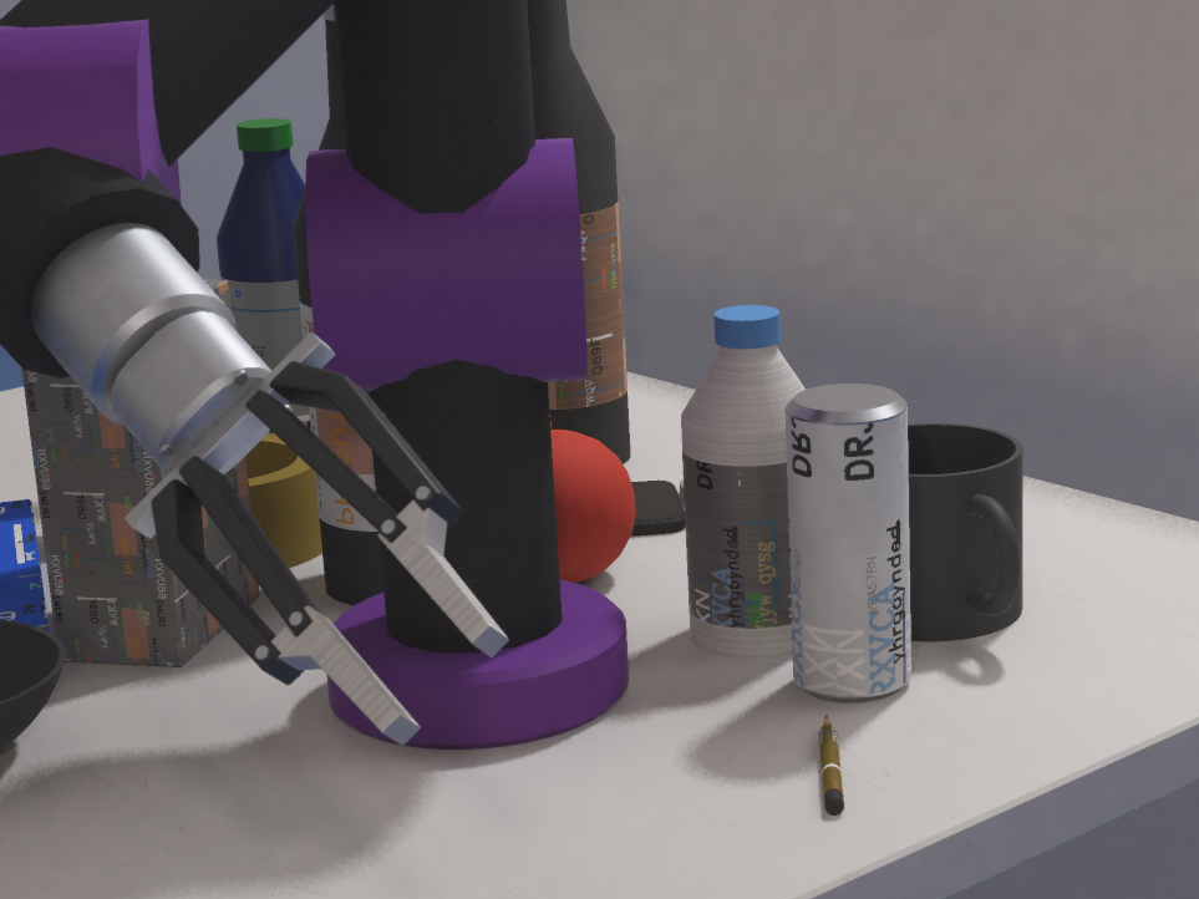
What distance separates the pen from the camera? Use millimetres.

1084 mm

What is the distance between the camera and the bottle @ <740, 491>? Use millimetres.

1200 mm

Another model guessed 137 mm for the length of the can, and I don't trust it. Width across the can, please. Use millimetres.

52 mm

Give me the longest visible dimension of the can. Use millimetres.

140 mm

